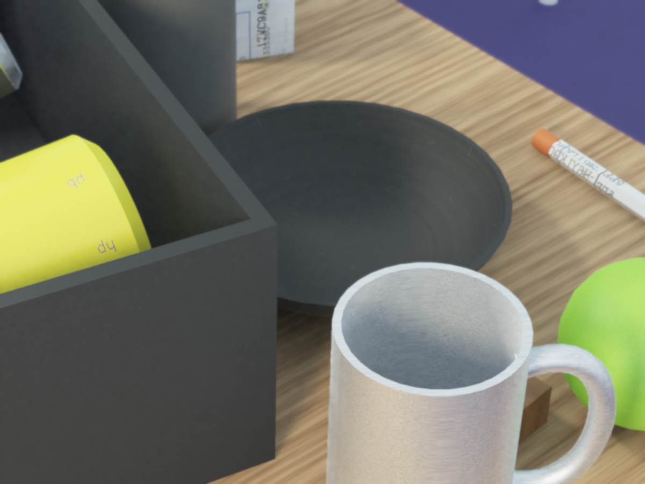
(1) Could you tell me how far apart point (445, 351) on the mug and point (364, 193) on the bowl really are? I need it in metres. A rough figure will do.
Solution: 0.19 m
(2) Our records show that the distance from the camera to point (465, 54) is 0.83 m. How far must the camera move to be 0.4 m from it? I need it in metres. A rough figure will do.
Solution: 0.43 m
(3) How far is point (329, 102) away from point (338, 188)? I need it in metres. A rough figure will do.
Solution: 0.04 m
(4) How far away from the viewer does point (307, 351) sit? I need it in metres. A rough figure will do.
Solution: 0.65 m
